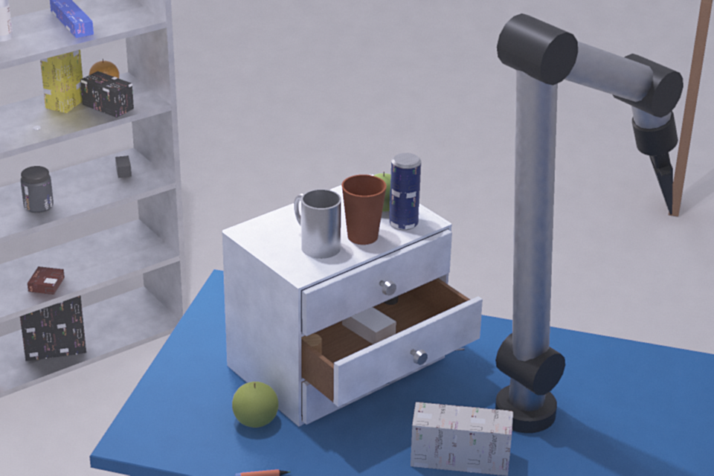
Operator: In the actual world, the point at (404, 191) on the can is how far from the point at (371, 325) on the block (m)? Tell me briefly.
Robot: ~0.26 m
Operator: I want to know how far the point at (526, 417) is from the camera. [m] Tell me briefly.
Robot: Maybe 2.56 m.
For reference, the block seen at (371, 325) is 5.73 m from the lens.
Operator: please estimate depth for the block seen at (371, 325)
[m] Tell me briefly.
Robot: That's given as 5.73 m.
